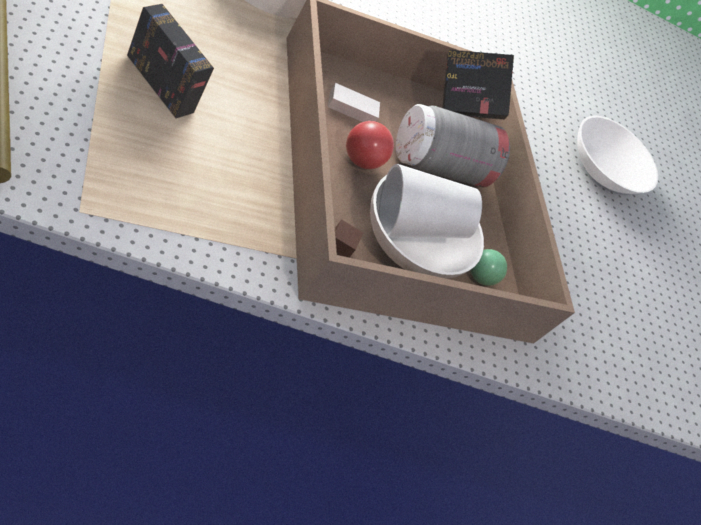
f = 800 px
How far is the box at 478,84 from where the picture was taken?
roughly 100.1 centimeters
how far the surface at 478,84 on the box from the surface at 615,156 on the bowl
roughly 35.2 centimeters
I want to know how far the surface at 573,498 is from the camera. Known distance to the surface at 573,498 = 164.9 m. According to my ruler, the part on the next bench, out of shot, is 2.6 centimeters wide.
It looks closer to 164.9 centimeters, so I'd double-check that 164.9 m.
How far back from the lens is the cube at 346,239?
roughly 85.8 centimeters
